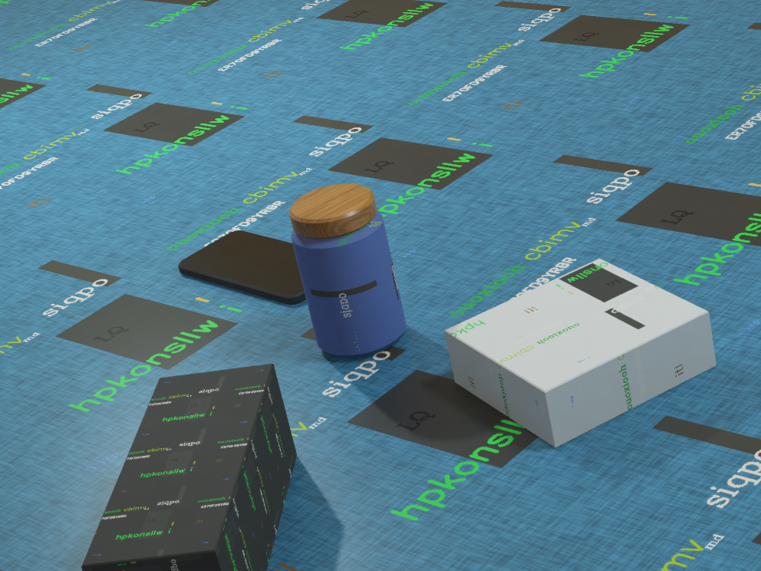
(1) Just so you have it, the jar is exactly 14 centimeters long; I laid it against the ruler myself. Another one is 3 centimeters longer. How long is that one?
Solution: 17 centimeters
